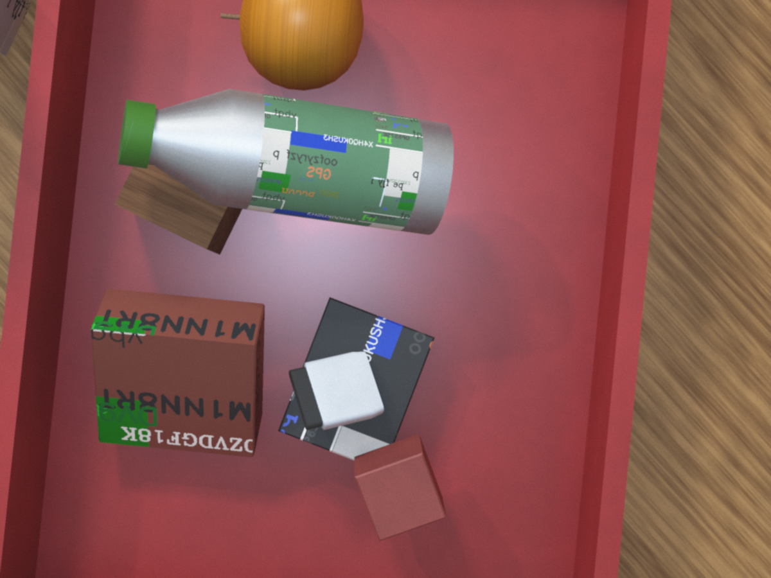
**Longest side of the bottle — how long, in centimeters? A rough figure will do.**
15

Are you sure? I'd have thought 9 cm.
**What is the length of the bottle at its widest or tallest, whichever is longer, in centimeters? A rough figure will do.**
15

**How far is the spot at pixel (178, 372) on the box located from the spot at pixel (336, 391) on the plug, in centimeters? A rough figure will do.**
8

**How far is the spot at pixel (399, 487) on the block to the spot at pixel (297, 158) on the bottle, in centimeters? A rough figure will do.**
16

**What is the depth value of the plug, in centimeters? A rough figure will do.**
70

